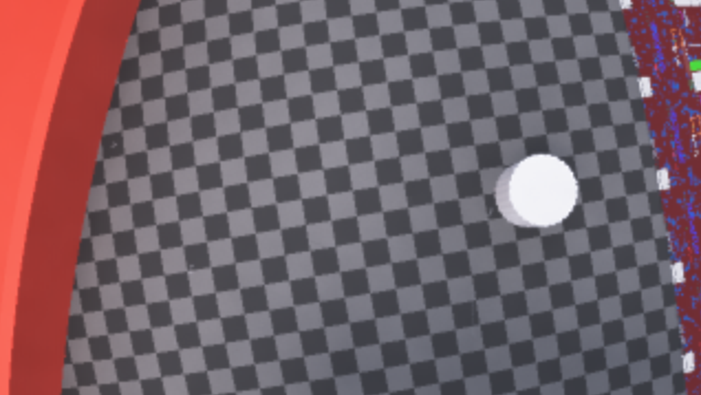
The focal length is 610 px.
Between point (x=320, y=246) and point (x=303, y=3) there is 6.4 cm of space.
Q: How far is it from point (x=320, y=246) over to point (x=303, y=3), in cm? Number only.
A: 6.4
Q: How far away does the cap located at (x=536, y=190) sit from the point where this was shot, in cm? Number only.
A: 13.6
